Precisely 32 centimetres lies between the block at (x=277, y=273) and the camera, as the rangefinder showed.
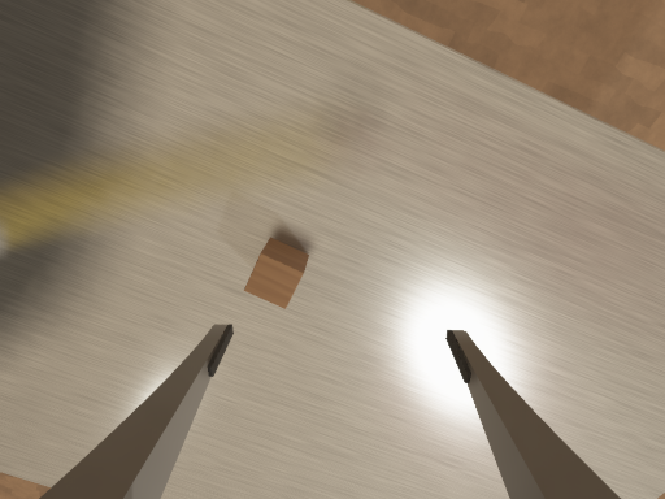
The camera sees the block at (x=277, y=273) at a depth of 32 centimetres.
